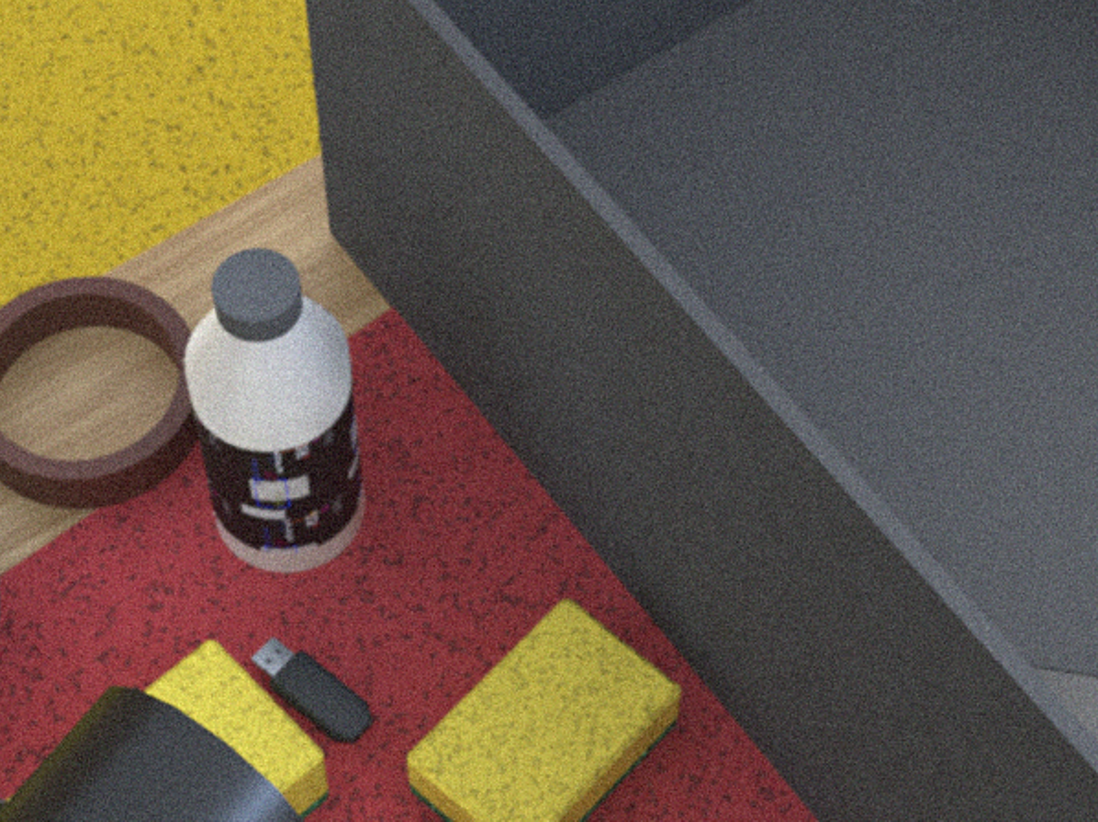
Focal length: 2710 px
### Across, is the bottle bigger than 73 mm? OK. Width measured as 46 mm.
No.

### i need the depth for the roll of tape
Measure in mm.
About 883 mm.

